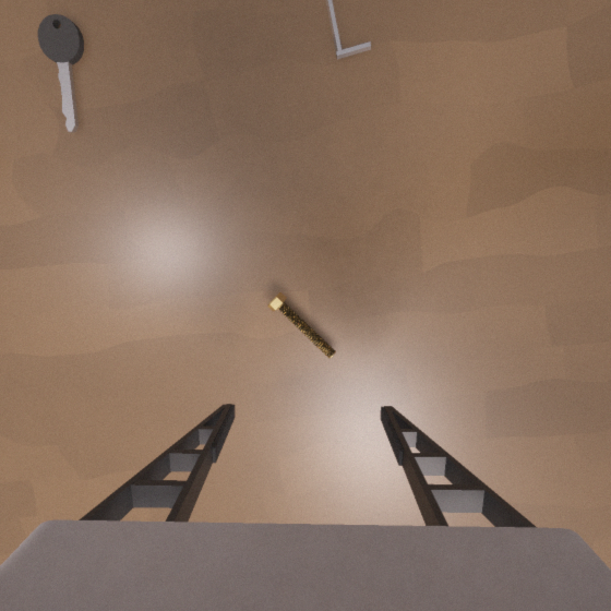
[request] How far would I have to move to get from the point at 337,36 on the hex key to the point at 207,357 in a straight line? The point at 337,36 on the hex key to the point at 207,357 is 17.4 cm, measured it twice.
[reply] 17.4 cm
